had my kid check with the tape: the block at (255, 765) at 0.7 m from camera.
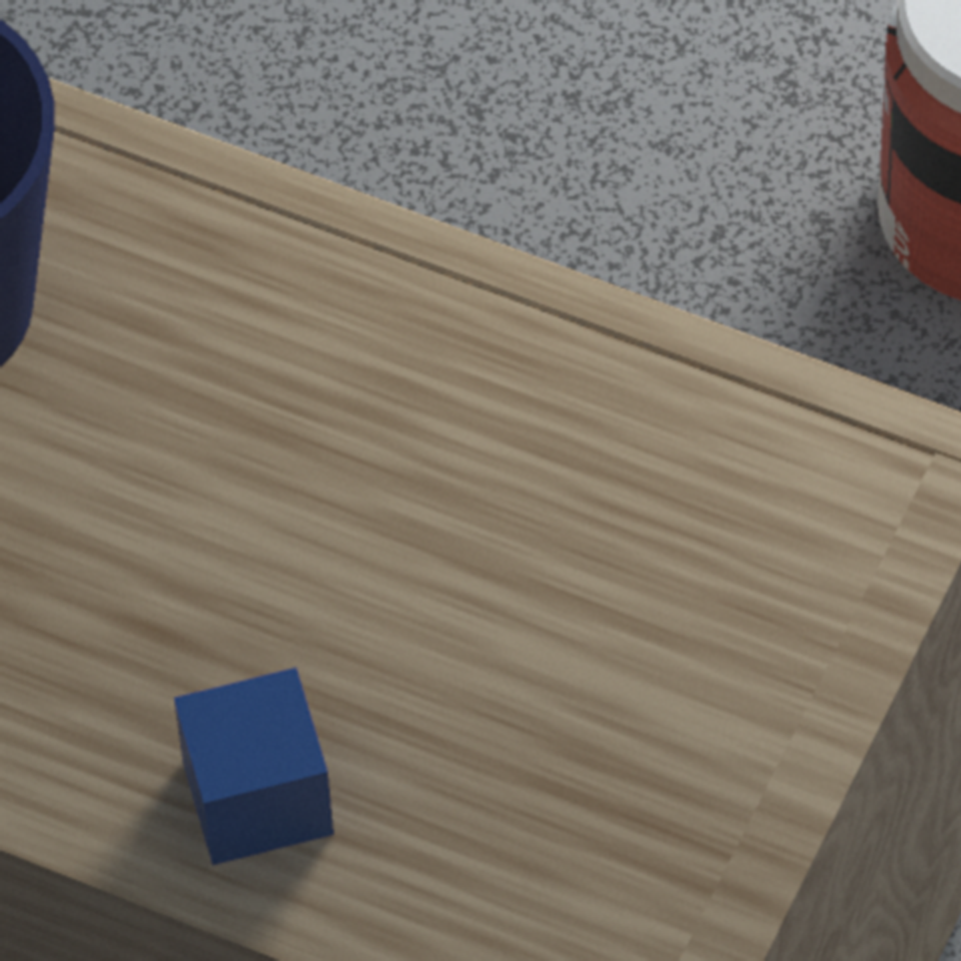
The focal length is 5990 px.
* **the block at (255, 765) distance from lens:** 0.7 m
